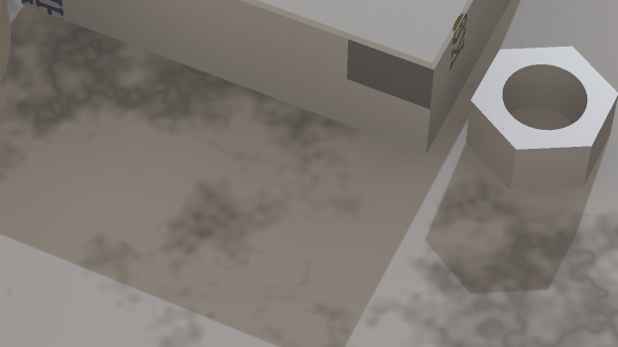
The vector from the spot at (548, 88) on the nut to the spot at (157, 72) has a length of 0.08 metres.
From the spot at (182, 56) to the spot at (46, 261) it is 0.06 metres.
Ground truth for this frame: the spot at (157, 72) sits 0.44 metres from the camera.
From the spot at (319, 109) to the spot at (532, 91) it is 0.05 metres.
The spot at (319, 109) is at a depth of 0.43 metres.
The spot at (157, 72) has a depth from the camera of 0.44 metres.
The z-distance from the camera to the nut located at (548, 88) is 0.43 metres.
